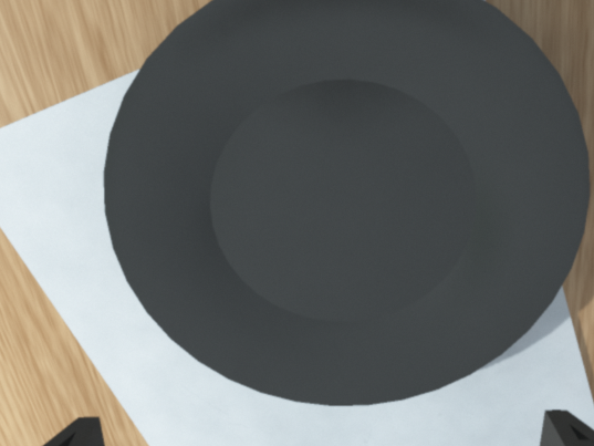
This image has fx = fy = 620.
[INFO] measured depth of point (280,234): 28.8 cm
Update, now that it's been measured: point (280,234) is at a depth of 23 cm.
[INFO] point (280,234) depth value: 23 cm
